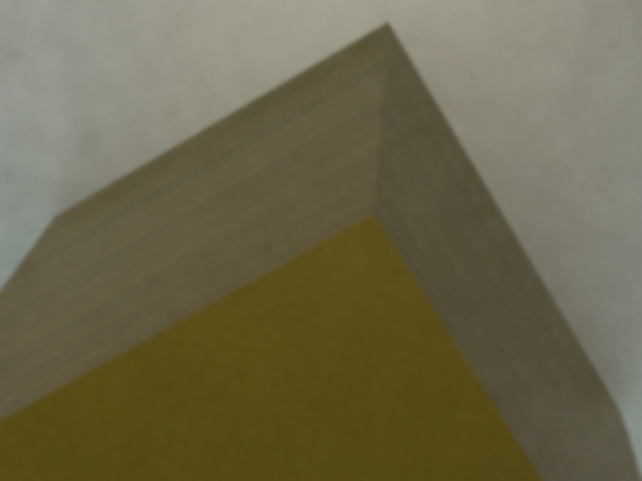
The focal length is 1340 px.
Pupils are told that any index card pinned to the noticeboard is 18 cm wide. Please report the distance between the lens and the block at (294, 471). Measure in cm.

10.8

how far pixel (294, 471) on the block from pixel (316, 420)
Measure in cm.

0.5

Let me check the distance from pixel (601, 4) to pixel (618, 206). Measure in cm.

2.7

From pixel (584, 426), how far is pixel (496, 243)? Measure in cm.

2.4

